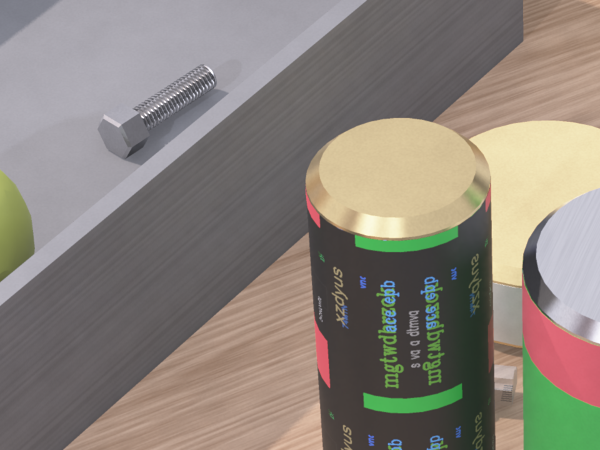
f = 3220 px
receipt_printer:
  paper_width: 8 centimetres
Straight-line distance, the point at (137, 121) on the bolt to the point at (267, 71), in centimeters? 9 centimetres
